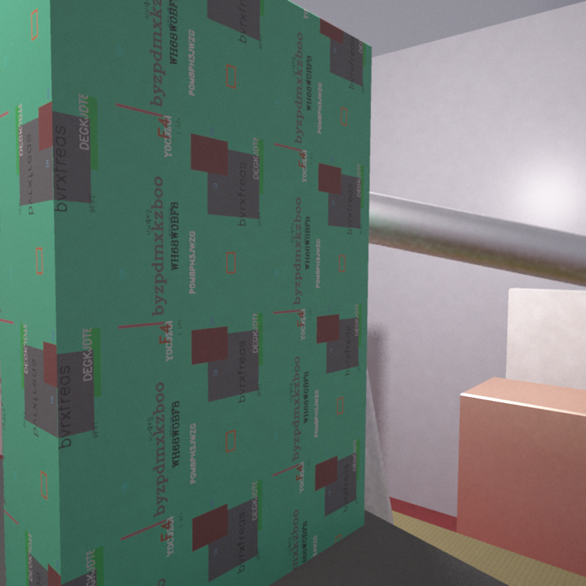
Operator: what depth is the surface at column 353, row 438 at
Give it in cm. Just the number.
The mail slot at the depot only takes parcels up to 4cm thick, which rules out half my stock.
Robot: 31
